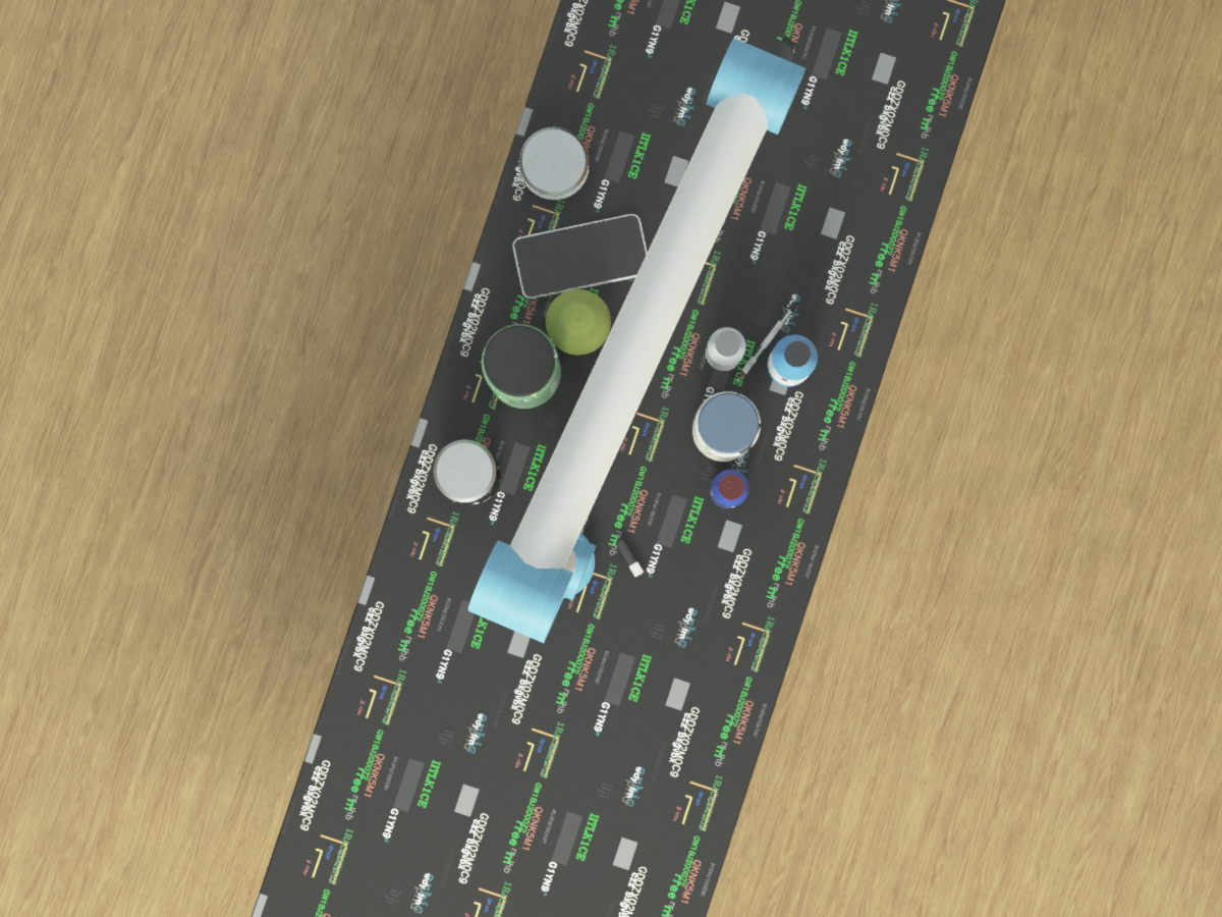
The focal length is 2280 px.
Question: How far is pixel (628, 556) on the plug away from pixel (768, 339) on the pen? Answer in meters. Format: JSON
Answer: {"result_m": 0.32}

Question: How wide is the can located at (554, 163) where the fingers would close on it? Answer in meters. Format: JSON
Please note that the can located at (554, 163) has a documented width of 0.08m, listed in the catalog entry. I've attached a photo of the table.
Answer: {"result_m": 0.08}

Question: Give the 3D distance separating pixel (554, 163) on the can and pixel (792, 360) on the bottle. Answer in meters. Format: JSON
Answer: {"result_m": 0.37}

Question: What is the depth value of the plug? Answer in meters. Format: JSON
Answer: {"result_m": 2.67}

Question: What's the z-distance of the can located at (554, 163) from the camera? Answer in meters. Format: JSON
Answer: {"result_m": 2.67}

